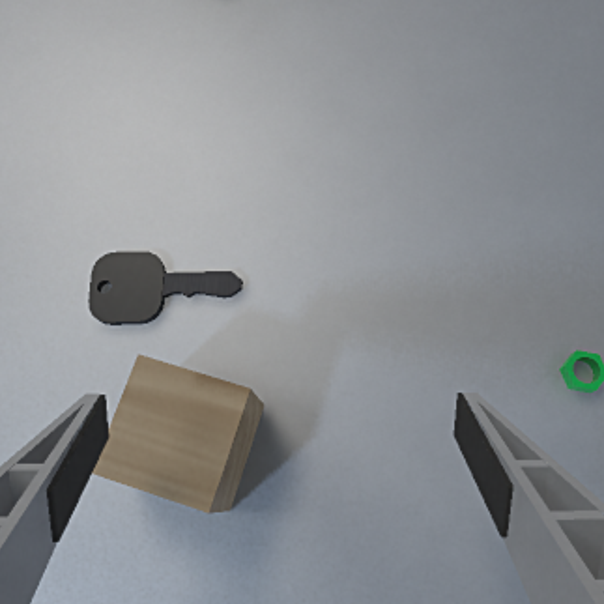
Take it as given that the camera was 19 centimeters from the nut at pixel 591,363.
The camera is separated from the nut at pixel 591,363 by 19 centimeters.
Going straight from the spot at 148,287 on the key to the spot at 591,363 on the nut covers 13 centimeters.
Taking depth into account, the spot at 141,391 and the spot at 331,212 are 8 centimeters apart.
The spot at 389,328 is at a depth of 20 centimeters.
